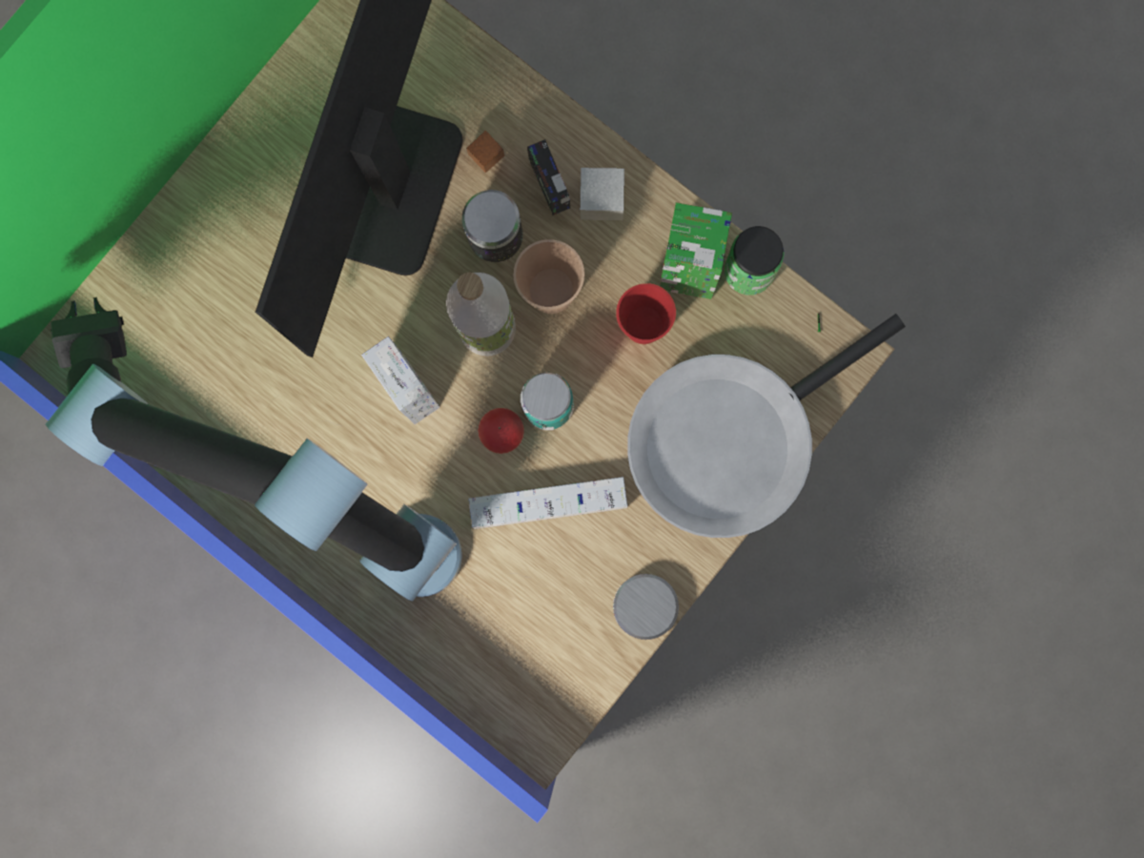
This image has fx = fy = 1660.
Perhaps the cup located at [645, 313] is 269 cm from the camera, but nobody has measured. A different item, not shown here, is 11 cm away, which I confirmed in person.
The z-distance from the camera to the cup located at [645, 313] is 222 cm.
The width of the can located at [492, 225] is 7 cm.
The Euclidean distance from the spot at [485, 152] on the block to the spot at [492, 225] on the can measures 14 cm.
